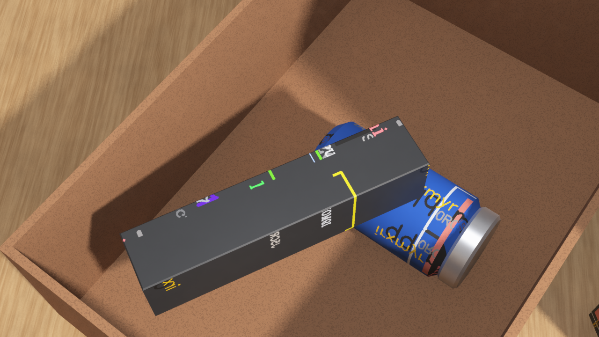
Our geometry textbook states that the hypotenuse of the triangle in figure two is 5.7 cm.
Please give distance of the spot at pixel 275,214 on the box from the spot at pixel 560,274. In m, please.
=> I'd say 0.224 m.
